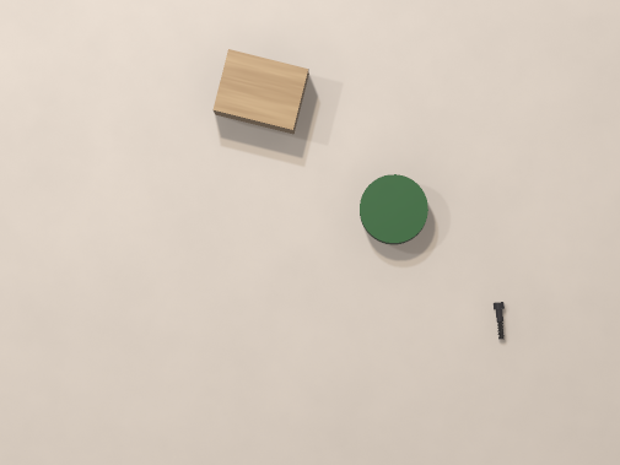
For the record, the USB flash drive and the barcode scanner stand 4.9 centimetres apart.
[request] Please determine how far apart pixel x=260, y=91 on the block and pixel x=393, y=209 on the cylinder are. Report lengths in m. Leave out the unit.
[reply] 0.13
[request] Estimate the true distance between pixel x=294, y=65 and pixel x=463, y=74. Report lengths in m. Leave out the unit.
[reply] 0.13
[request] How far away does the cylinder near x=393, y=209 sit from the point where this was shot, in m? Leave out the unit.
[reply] 3.21
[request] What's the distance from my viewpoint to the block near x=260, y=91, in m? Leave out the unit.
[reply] 3.2
